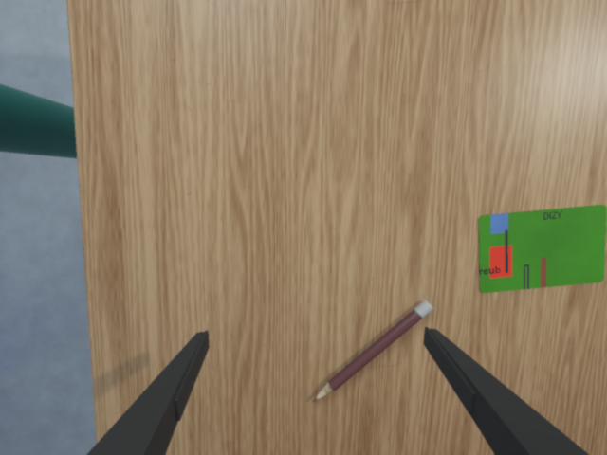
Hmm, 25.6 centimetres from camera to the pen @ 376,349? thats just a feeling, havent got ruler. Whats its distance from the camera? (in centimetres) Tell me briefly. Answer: 23.1 cm from the camera.
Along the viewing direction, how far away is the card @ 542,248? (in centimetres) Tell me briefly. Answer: Somewhere near 23 cm.
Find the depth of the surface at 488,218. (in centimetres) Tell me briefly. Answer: I'd say 22.6 cm.
